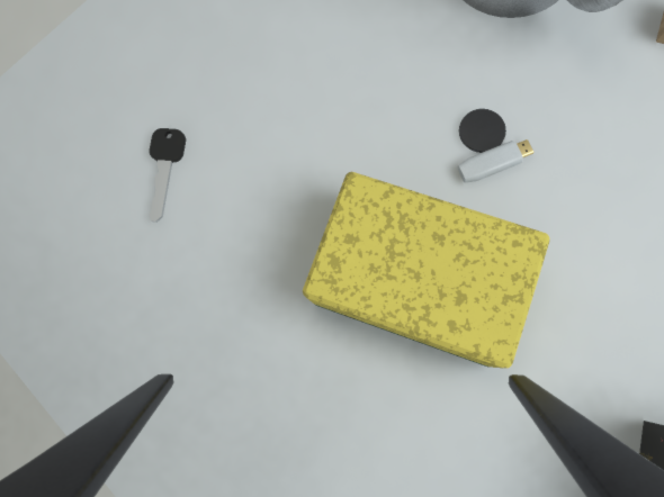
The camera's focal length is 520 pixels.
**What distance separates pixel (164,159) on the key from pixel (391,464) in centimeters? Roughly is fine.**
I get 19 centimetres.

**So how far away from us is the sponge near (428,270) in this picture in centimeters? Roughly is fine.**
Estimated at 22 centimetres.

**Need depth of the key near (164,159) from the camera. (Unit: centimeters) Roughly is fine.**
28 centimetres or so.

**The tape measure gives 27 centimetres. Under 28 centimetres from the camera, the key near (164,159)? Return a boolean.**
true

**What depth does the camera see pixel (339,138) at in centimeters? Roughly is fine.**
The depth is 27 centimetres.

